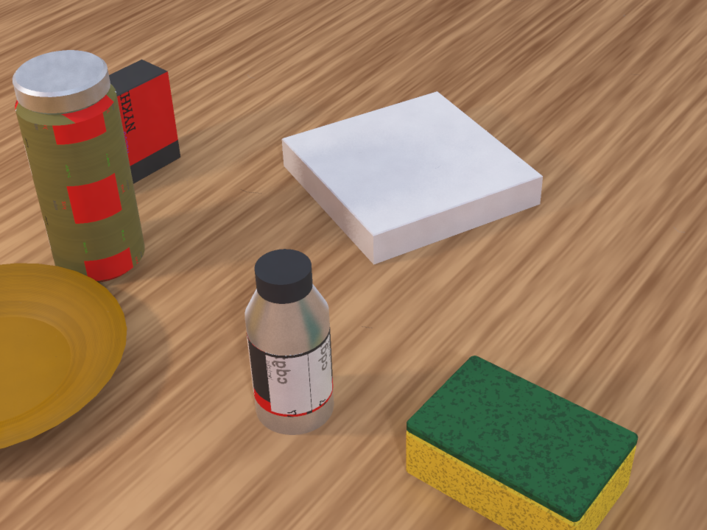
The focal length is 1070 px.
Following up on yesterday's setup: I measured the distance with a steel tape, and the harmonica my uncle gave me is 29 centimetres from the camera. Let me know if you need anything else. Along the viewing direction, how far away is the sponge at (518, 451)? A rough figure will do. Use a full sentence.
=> The distance from the camera to the sponge at (518, 451) is 54 centimetres.
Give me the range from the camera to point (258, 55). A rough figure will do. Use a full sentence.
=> The depth of point (258, 55) is 97 centimetres.
